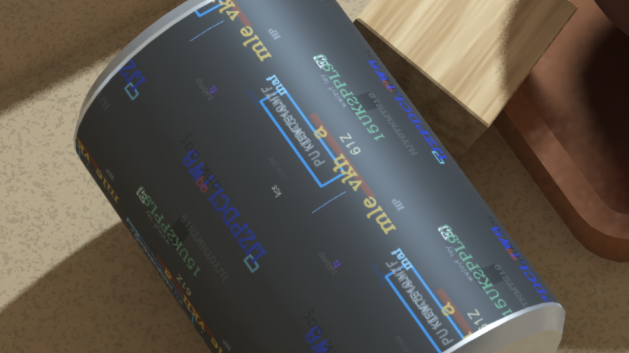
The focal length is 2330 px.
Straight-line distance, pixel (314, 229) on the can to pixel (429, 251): 2.6 cm.
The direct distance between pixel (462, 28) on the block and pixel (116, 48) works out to 10.6 cm.
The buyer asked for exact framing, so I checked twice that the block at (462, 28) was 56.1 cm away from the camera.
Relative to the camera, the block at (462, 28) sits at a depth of 56.1 cm.
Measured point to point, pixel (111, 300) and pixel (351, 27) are 9.4 cm apart.
